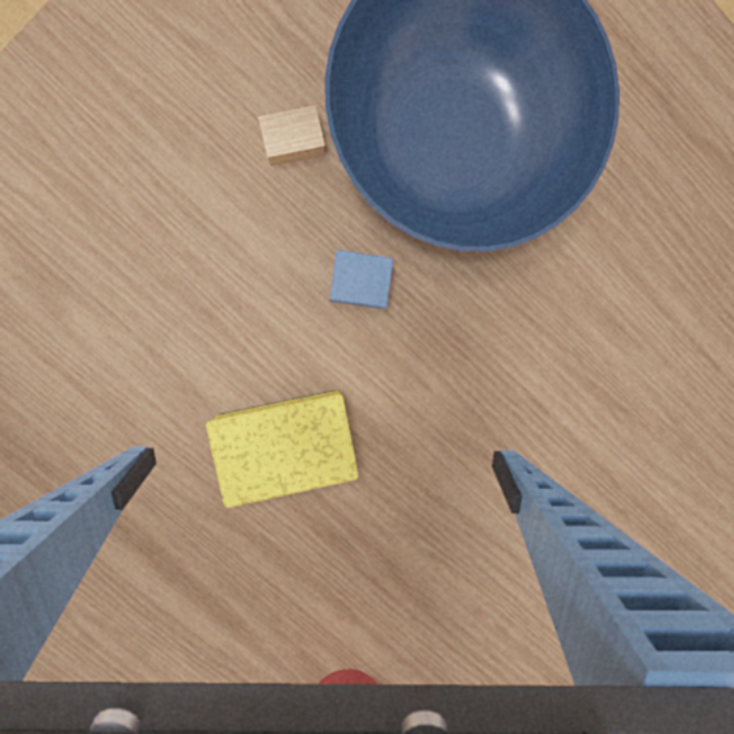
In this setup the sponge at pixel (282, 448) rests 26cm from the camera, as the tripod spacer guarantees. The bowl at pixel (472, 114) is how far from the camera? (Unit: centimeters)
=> 28.4
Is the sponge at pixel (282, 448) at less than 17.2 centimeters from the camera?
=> no
